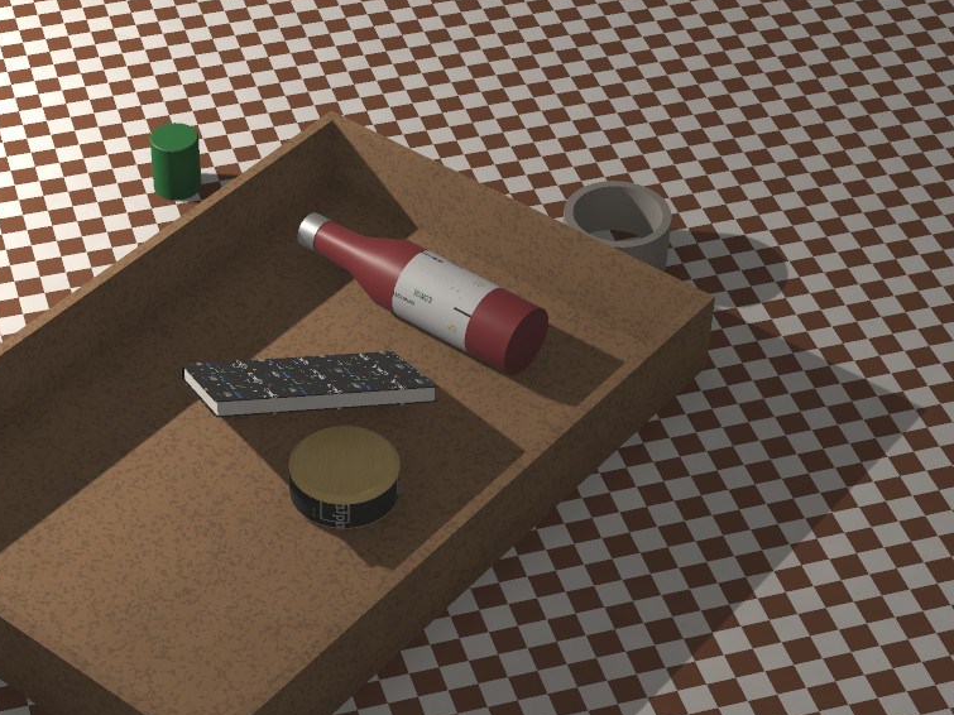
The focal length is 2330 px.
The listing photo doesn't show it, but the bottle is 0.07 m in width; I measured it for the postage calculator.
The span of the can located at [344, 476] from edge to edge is 0.1 m.
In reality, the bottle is 0.07 m wide.
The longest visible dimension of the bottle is 0.28 m.
